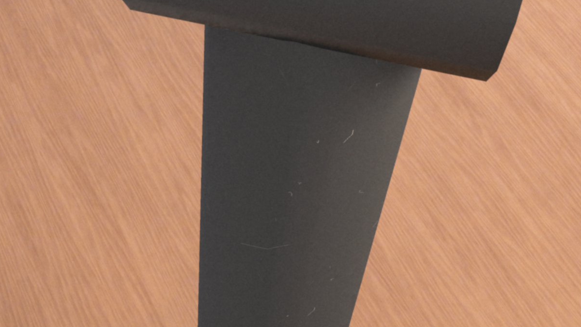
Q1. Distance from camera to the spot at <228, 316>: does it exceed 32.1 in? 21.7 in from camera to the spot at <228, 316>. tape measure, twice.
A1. No.

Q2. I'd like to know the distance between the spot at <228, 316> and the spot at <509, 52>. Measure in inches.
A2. 33.2 in.

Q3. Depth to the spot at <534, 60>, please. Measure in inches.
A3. 51.9 in.

